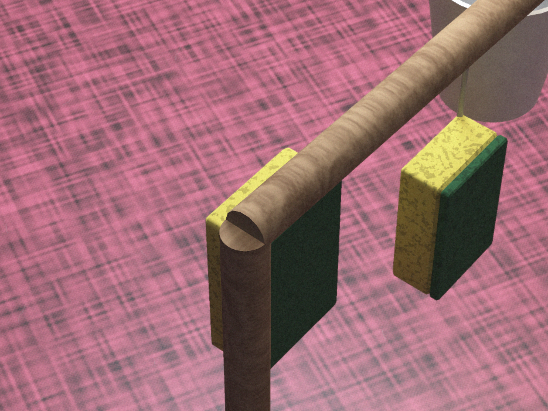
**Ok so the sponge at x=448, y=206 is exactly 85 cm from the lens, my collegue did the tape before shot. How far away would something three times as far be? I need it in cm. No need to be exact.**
255

